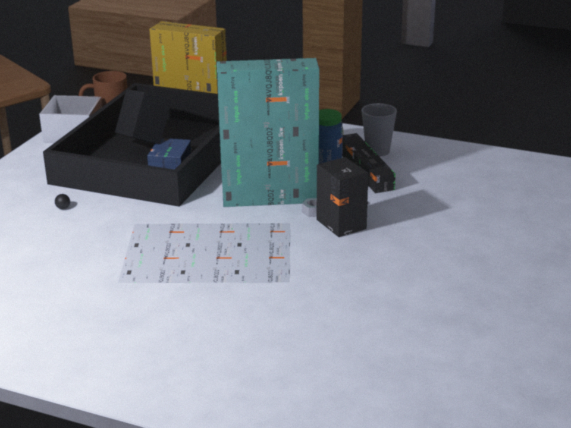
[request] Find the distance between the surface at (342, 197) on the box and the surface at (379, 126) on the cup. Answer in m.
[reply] around 0.35 metres
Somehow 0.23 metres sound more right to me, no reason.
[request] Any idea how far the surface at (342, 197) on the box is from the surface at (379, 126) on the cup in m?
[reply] around 0.35 metres
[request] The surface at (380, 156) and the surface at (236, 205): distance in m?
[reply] around 0.38 metres
